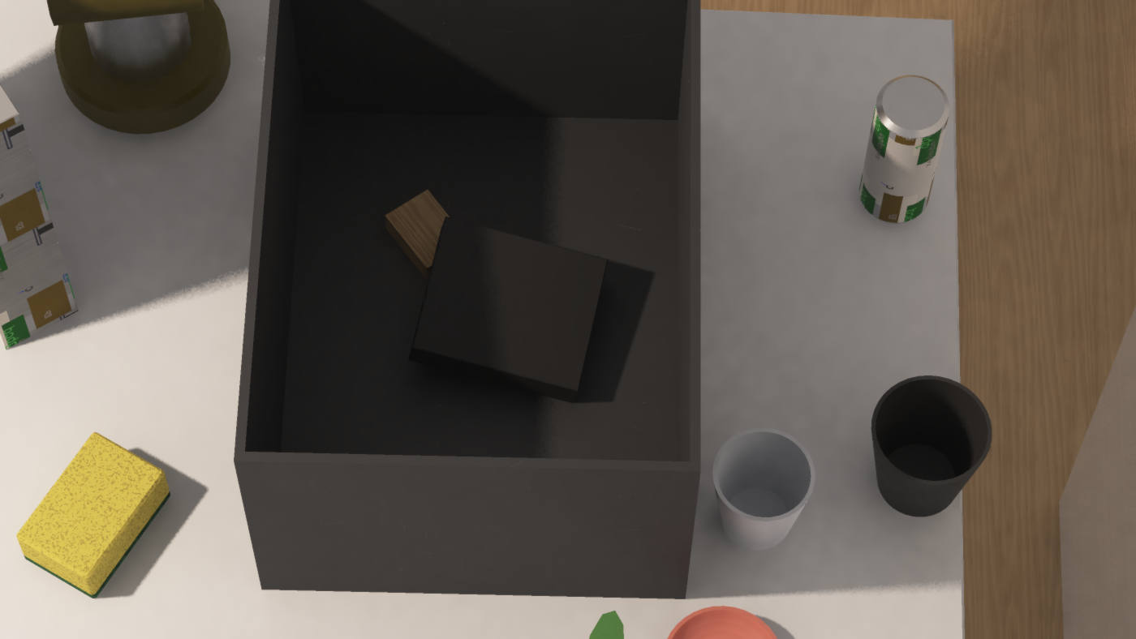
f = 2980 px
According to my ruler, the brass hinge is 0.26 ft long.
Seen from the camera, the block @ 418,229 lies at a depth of 7.3 ft.
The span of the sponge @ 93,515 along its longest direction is 0.3 ft.
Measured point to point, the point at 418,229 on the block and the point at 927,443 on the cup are 1.3 ft apart.
